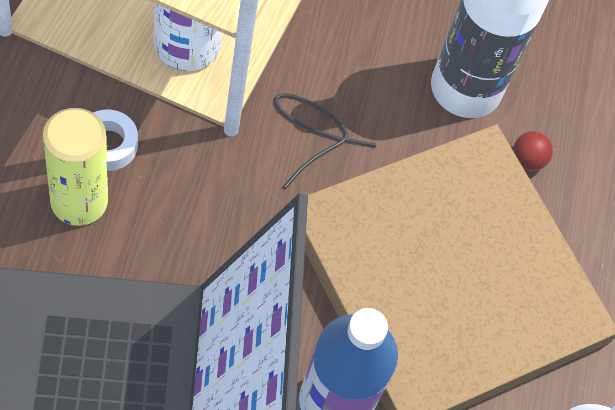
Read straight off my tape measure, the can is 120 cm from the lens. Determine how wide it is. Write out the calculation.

Depth ≈ 120.0 cm, as given
Edges: (46, 168), (106, 165)
Size in the image = sqrt((106 - 46)^2 + (168 - 165)^2) = 60 px
Focal length ≈ 1350 px
Actual size = depth * size in the image / focal length = 120.0 * 60 / 1350 = 5.3 cm
